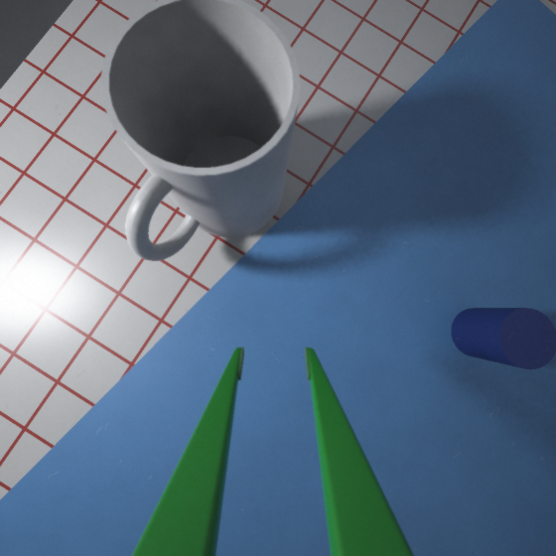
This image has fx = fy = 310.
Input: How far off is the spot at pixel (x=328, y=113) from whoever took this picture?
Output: Approx. 9 inches
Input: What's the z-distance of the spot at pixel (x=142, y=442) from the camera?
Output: Approx. 8 inches
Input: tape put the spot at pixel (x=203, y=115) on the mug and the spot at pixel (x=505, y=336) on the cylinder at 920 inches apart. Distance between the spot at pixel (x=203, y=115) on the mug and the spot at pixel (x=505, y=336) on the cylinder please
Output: That 920 inches doesn't fit this picture. I'd estimate 9 inches.
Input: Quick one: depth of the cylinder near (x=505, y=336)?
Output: Approx. 7 inches
